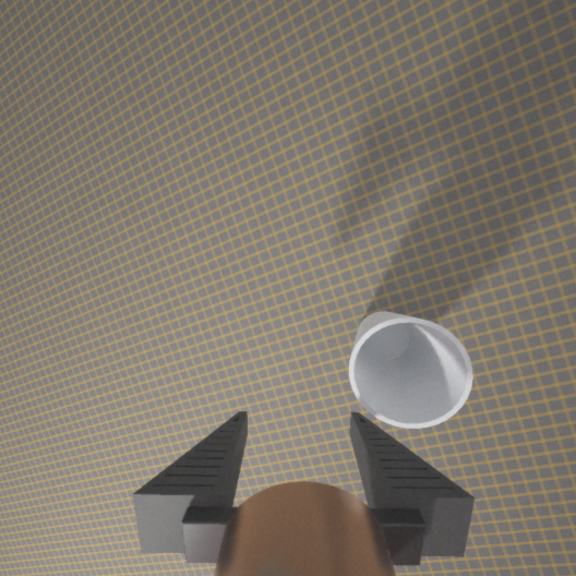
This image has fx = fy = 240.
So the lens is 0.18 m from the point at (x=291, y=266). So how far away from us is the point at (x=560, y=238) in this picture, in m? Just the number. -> 0.143
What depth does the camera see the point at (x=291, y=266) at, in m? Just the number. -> 0.18
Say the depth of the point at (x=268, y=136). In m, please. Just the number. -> 0.177
